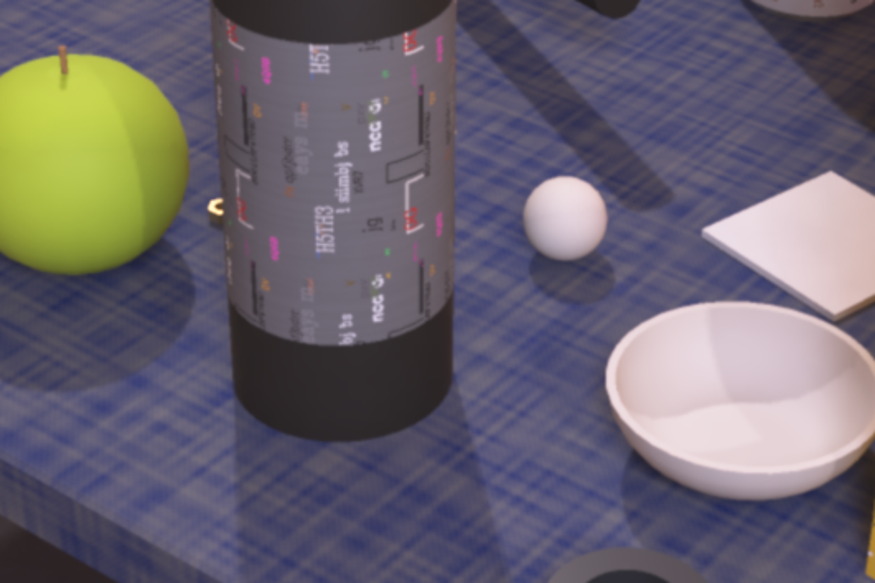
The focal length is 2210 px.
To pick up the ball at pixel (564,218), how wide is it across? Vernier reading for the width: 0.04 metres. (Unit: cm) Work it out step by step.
Real size = 4.0 cm (as stated)
Answer: 4.0 cm
